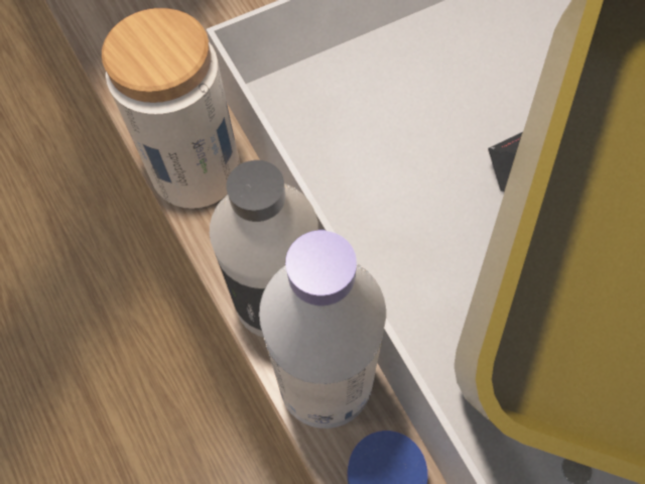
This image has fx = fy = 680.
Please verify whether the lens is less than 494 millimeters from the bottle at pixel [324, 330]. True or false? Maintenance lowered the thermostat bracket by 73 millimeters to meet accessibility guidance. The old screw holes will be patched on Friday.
true

